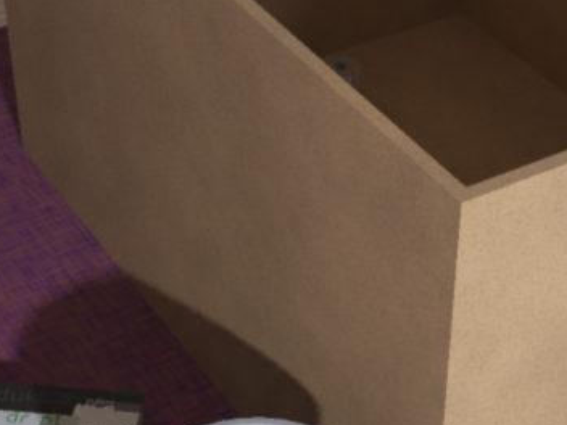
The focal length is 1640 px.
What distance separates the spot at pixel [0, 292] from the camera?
822 millimetres

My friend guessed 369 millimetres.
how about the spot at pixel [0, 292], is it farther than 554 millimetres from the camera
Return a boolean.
True

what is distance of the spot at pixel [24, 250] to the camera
849 millimetres

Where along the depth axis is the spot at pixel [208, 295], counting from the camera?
737 millimetres

